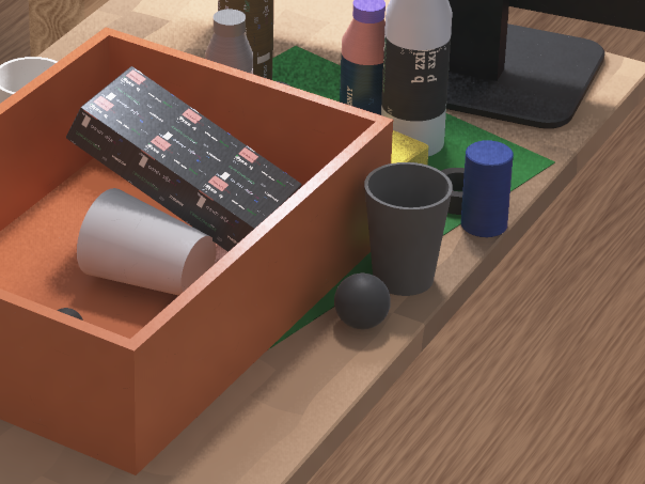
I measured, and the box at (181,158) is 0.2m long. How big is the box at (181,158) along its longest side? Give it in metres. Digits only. 0.2
